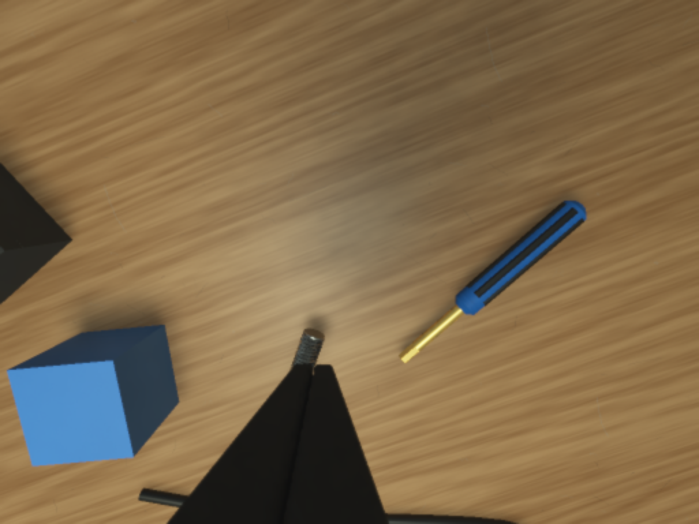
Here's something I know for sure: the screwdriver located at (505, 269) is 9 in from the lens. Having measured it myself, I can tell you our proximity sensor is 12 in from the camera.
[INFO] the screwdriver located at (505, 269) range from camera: 9 in.
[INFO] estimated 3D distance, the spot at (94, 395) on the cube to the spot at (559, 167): 12 in.
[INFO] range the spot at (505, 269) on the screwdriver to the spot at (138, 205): 9 in.
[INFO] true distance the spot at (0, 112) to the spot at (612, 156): 15 in.
